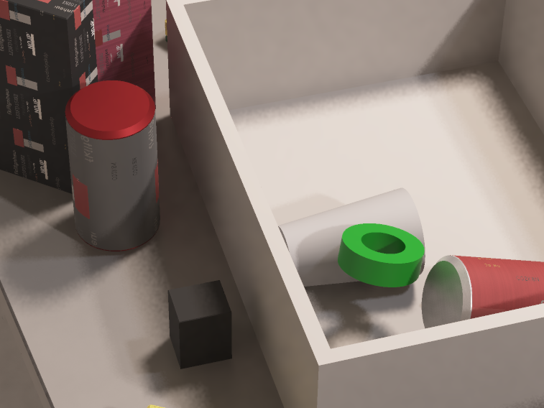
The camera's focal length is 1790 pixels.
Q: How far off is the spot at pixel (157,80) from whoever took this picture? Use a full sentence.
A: The spot at pixel (157,80) sits 152 cm from the camera.
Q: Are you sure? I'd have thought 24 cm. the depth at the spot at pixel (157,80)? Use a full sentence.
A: The z-distance from the camera to the spot at pixel (157,80) is 152 cm.
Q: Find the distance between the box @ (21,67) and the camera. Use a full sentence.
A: The distance from the camera to the box @ (21,67) is 135 cm.
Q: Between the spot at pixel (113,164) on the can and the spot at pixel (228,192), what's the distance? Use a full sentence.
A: The spot at pixel (113,164) on the can and the spot at pixel (228,192) are 9 cm apart.
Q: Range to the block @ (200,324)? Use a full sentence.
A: The camera is separated from the block @ (200,324) by 126 cm.
